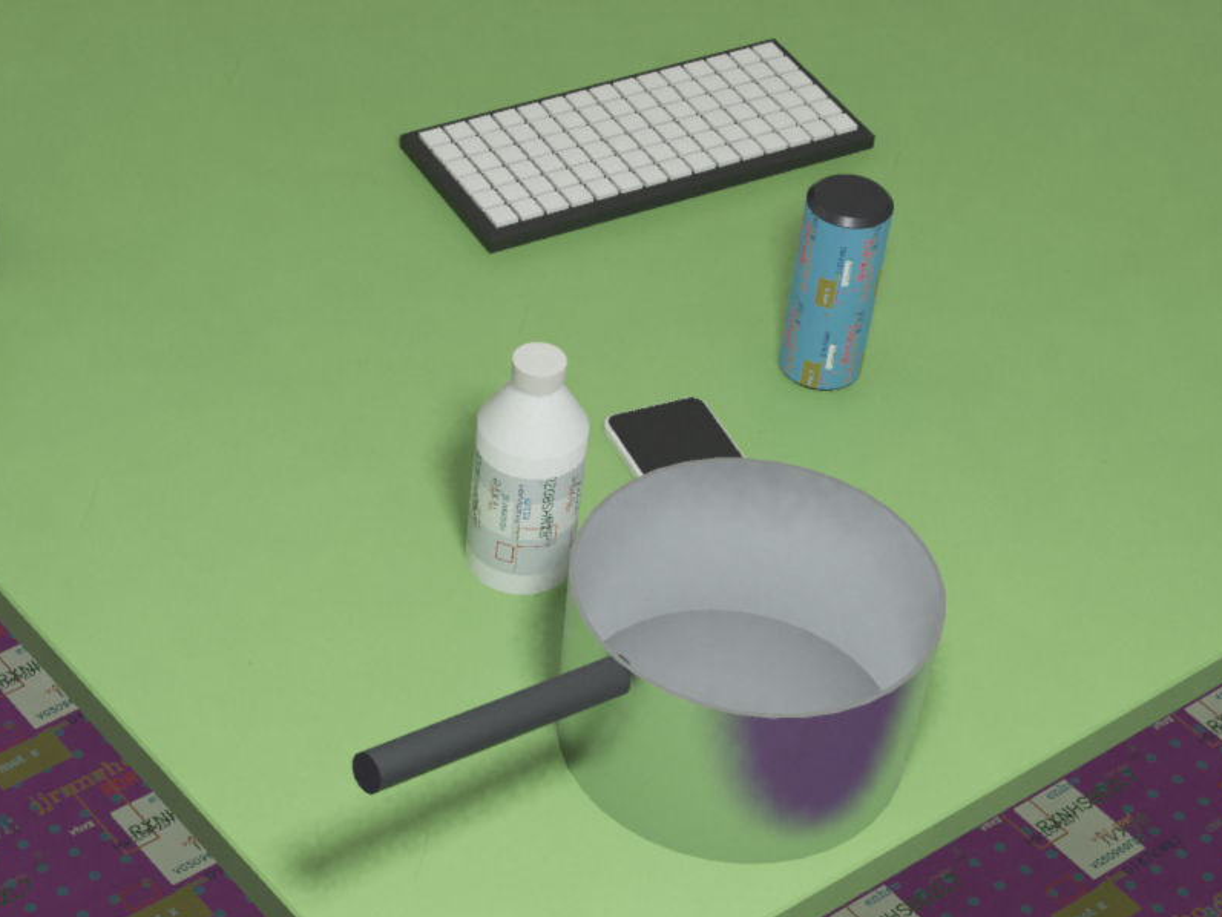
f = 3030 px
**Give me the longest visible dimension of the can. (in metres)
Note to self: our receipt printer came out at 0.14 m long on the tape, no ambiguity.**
Estimated 0.14 m.

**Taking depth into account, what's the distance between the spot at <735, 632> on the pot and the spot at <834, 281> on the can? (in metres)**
Around 0.25 m, point to point.

